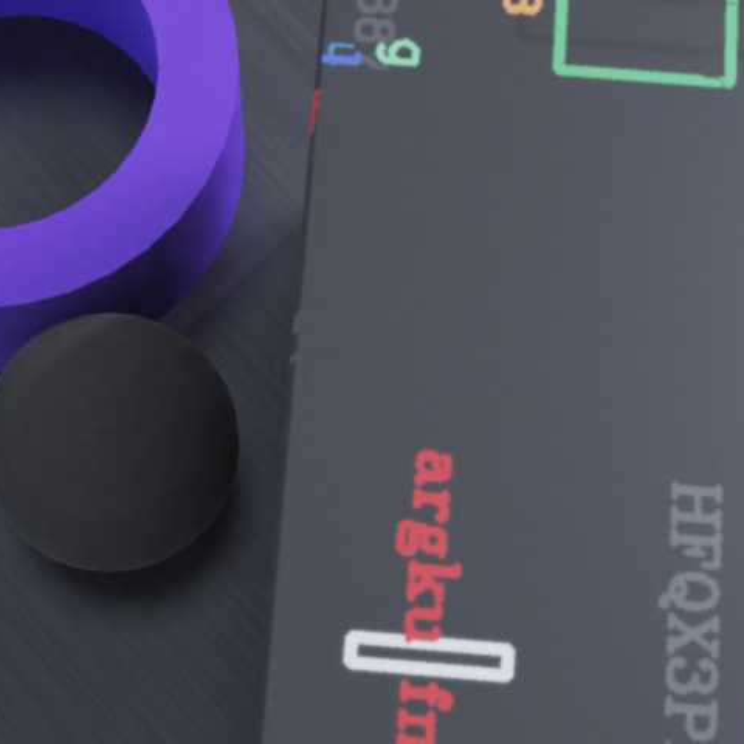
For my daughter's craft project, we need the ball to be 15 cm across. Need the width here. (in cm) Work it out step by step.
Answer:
Depth: about 41.5 cm
Edges: (18, 533), (200, 351)
Span in the image = sqrt((200 - 18)^2 + (533 - 351)^2) = 257 px
Focal length: about 1940 px
Actual span = depth * span in the image / focal length = 41.5 * 257 / 1940 = 5.5 cm
